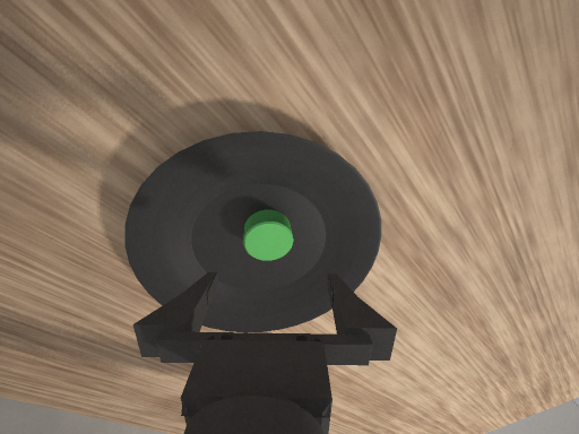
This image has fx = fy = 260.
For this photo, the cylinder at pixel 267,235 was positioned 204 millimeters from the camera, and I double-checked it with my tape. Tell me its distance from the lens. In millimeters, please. 204 mm
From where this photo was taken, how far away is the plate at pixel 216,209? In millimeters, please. Around 209 mm
